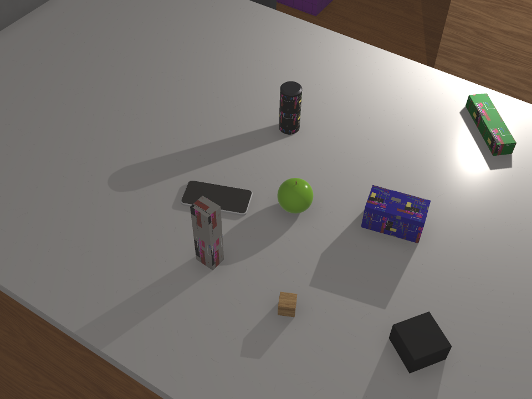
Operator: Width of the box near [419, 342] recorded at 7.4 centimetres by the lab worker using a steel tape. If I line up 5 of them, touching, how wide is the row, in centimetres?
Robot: That comes to 37 centimetres.
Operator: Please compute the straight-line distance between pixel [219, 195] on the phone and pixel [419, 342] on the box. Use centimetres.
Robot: 45.2 centimetres
